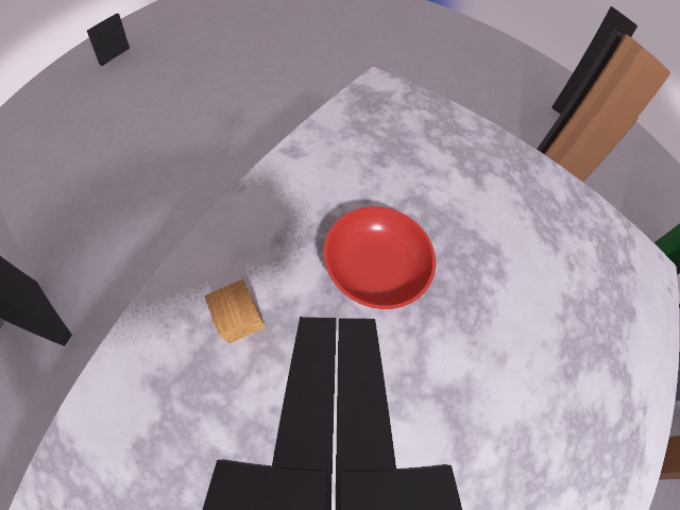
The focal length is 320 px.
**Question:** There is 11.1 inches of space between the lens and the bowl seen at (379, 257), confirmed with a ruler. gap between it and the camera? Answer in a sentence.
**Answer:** It's 11.1 inches.

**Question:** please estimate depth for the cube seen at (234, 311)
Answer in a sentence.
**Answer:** The camera is 8.6 inches from the cube seen at (234, 311).

